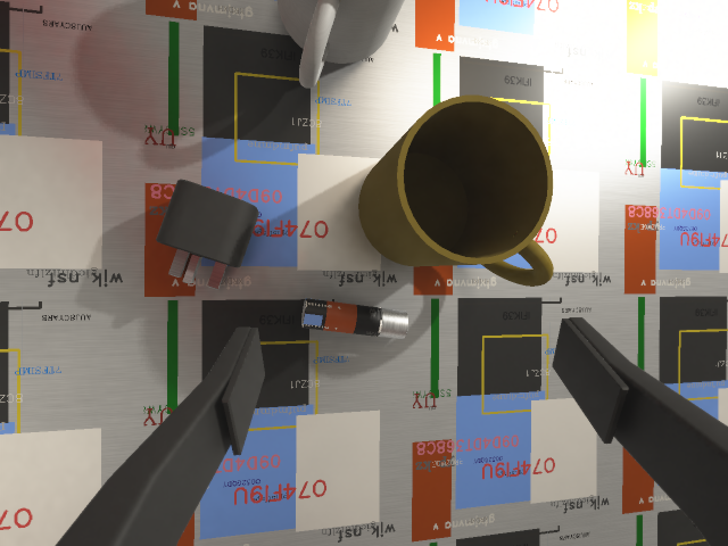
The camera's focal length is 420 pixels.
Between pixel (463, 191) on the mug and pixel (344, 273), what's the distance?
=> 0.098 meters.
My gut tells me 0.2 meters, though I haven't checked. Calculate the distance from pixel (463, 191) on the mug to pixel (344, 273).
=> 0.098 meters.
